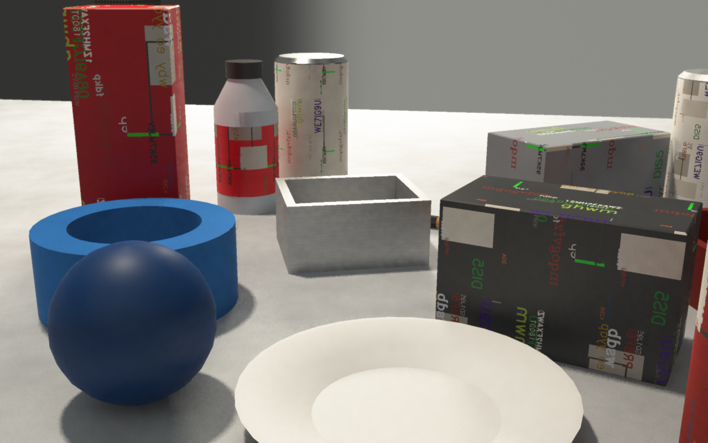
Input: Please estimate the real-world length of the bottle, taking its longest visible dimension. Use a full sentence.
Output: Along its longest axis, the bottle measures 12.5 cm.
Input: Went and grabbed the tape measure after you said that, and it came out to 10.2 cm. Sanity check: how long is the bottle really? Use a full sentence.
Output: The span of the bottle along its longest direction is 10.2 cm.
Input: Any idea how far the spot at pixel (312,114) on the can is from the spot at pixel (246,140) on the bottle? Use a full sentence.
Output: The segment joining the spot at pixel (312,114) on the can and the spot at pixel (246,140) on the bottle has a length of 6.4 cm.
